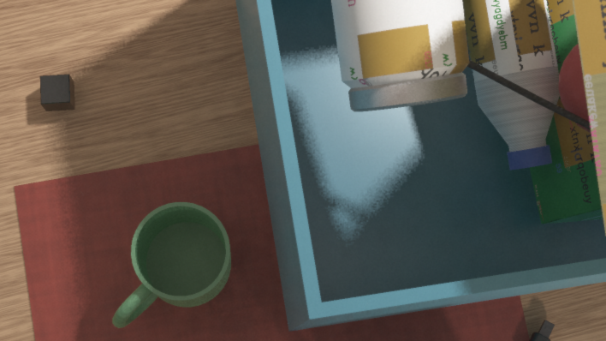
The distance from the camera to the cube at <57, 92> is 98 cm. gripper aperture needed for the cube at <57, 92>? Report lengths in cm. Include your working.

Distance = 98.0 cm, as given
Edges: (40, 93), (73, 92)
Apparent size = √((73 − 40)² + (93 − 92)²) = 33 px
Focal length ≈ 950 px
True size = distance × apparent size / focal length = 98.0 × 33 / 950 = 3.4 cm
